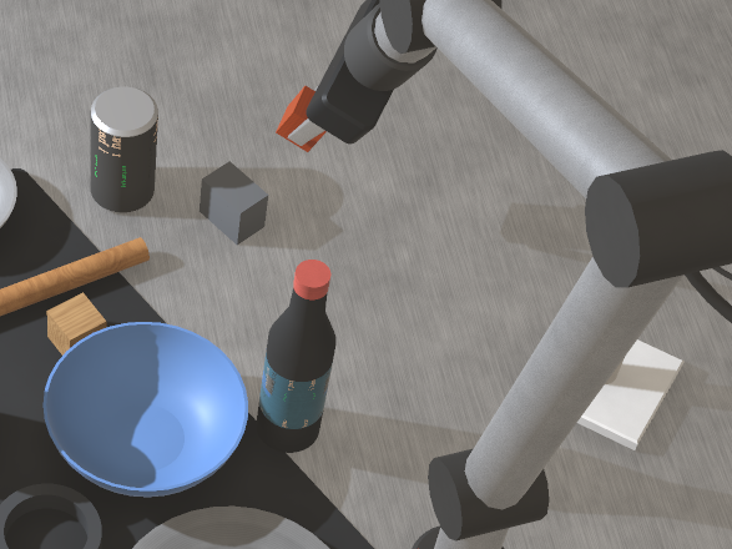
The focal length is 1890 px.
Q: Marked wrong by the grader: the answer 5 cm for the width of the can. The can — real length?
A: About 13 cm
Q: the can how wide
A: About 6 cm
